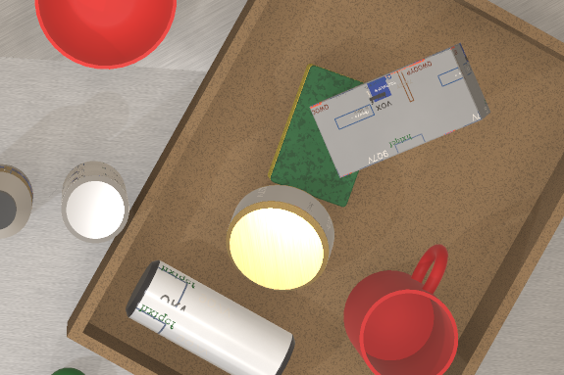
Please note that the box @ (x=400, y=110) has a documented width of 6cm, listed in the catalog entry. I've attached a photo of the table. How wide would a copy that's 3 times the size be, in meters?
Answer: 0.18 m
